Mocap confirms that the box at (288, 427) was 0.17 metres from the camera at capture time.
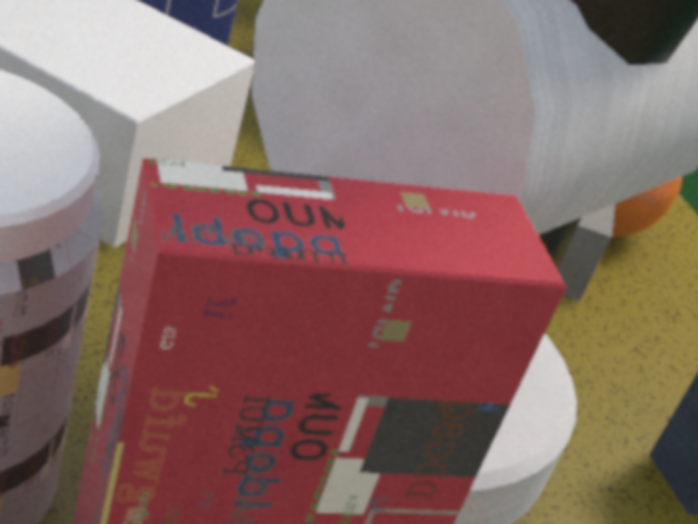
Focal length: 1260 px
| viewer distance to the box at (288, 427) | 0.17 metres. |
